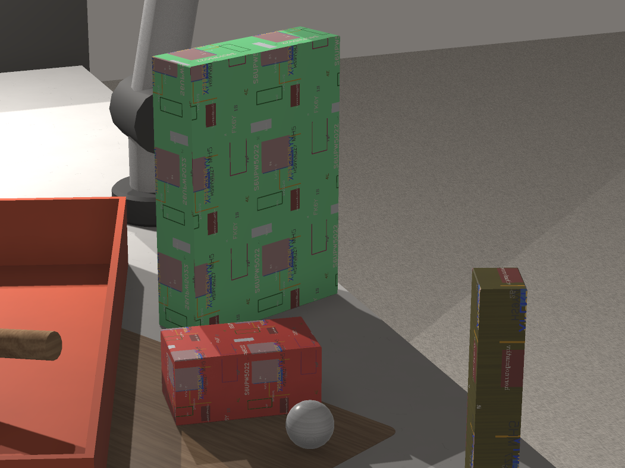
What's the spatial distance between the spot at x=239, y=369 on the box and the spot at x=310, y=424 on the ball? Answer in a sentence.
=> Measured in 3D, the distance from the spot at x=239, y=369 on the box to the spot at x=310, y=424 on the ball is 0.09 m.
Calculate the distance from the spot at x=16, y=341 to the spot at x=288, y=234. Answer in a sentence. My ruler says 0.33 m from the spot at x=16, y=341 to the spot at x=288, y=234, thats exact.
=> As the crow flies, the spot at x=16, y=341 to the spot at x=288, y=234 is 0.33 m.
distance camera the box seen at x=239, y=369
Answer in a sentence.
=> The camera sees the box seen at x=239, y=369 at a depth of 1.45 m.
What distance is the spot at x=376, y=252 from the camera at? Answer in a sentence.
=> Measured from the camera, the spot at x=376, y=252 is 4.5 m away.
